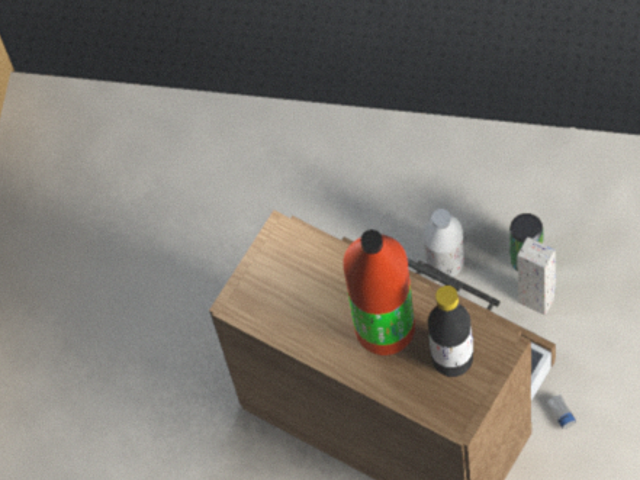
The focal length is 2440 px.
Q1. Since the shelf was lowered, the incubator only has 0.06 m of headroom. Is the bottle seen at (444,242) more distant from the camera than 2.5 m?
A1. Yes.

